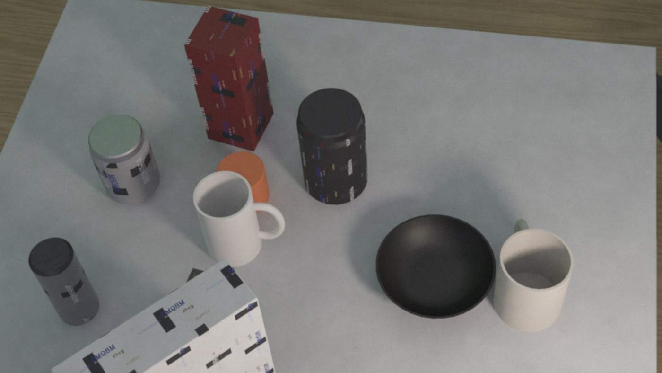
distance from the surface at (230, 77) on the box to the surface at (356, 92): 0.242 metres
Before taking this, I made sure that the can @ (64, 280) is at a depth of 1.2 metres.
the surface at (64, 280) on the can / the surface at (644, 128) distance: 0.804 metres
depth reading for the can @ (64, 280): 1.2 metres
